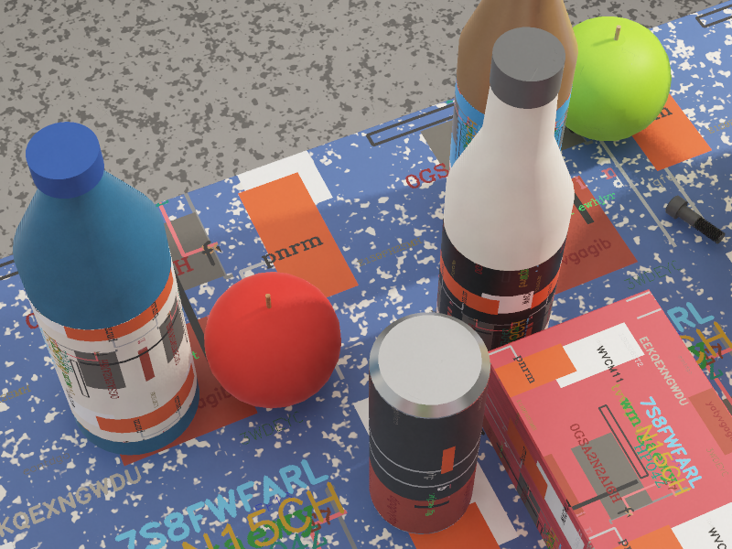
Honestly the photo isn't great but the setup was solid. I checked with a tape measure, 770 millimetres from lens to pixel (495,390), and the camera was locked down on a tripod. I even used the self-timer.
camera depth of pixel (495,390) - 770 millimetres
